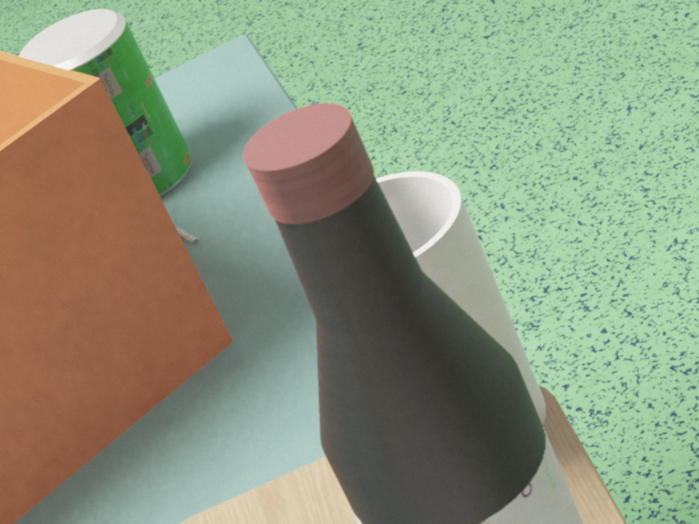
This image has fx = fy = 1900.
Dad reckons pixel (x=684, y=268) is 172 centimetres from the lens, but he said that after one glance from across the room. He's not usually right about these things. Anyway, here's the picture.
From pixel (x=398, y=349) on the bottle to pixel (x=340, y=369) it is 2 centimetres.
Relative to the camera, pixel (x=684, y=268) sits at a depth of 199 centimetres.
